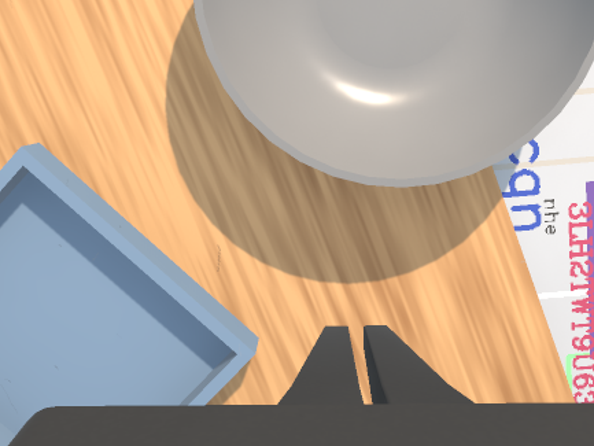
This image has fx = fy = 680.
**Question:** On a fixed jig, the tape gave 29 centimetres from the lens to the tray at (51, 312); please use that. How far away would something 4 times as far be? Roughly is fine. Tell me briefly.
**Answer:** Going by the figure you gave, it's 116 centimetres.

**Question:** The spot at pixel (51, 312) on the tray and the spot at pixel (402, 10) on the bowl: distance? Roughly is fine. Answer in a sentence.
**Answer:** In the real scene, the spot at pixel (51, 312) on the tray and the spot at pixel (402, 10) on the bowl are separated by 19 centimetres, point to point.

